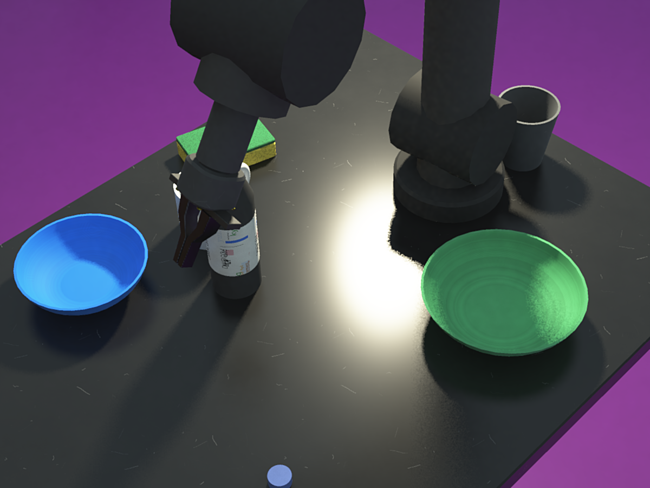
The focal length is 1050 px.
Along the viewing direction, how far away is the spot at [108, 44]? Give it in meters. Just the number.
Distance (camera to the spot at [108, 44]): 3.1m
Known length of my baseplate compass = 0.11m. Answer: 3.1
